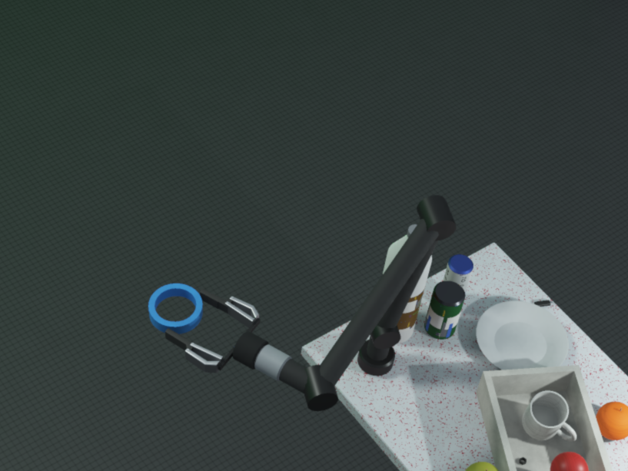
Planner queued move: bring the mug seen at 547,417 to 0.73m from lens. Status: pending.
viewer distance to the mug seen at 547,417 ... 2.82m.
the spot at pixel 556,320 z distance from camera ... 2.98m.
